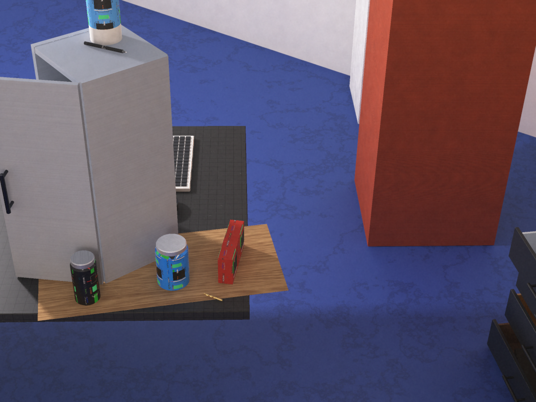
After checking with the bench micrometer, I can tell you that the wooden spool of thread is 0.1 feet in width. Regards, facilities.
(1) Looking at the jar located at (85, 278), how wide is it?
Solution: 0.2 feet
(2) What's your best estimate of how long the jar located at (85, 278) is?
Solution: 0.5 feet
